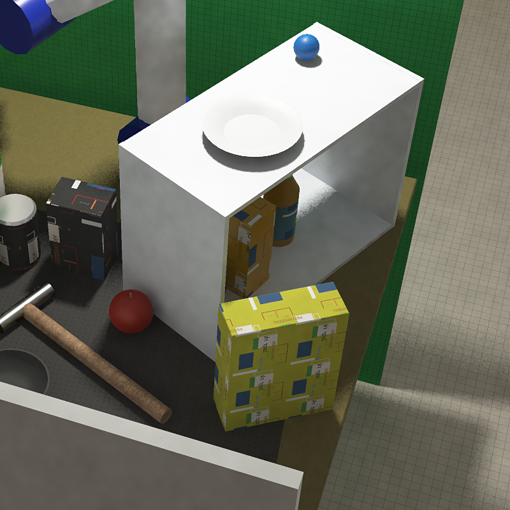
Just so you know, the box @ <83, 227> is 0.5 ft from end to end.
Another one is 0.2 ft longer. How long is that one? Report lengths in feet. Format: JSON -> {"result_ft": 0.7}
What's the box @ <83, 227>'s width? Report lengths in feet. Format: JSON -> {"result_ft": 0.3}
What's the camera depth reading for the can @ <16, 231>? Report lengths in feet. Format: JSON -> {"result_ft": 5.8}
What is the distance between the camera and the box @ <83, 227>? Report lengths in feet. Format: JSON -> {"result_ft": 5.8}
